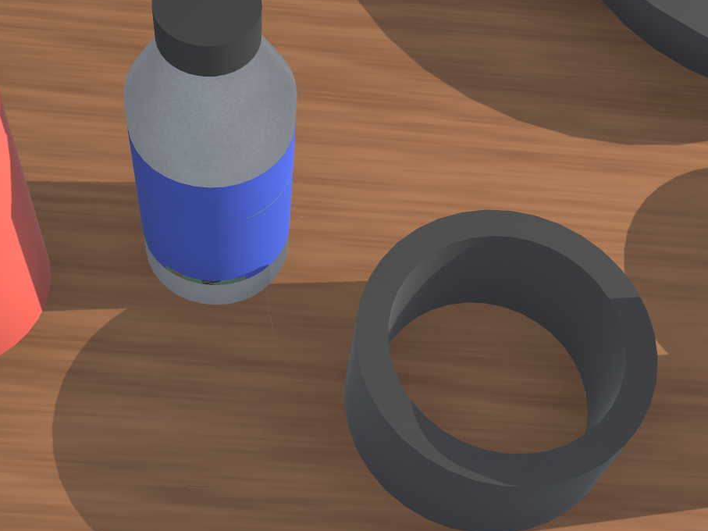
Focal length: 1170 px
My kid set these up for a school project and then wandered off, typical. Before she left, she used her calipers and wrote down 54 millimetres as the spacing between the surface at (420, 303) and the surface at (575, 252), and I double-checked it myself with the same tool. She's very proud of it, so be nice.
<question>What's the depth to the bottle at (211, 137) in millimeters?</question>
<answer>304 millimetres</answer>
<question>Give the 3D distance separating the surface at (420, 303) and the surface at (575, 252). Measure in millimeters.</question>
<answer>54 millimetres</answer>
